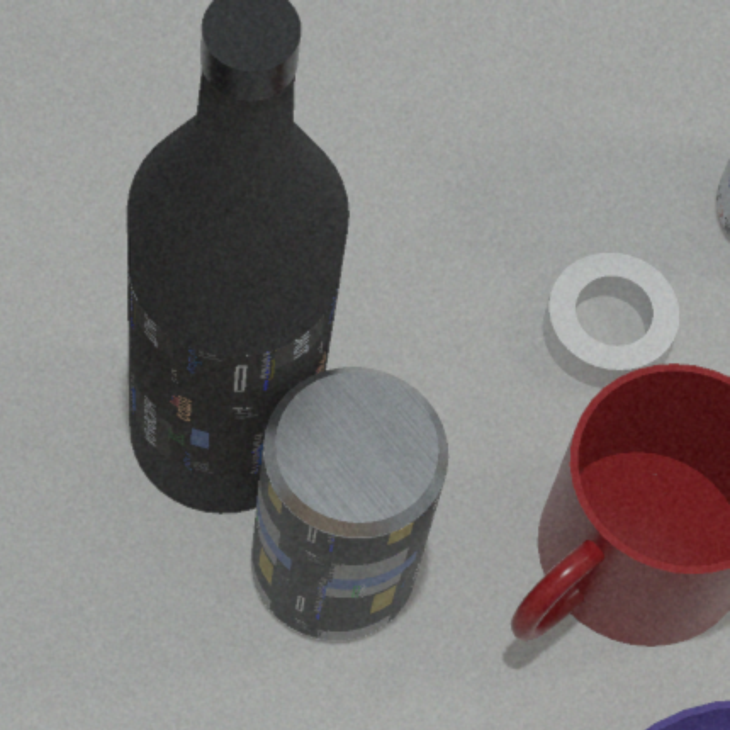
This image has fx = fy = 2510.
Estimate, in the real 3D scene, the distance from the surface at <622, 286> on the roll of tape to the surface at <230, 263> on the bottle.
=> As the crow flies, the surface at <622, 286> on the roll of tape to the surface at <230, 263> on the bottle is 0.27 m.
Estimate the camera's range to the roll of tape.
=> Measured from the camera, the roll of tape is 1.04 m away.
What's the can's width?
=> The width across the can works out to 0.06 m.
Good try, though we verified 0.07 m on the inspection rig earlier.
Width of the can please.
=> The can measures 0.07 m across.
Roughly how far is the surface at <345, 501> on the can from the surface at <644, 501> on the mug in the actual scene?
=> Going straight from the surface at <345, 501> on the can to the surface at <644, 501> on the mug covers 0.2 m.
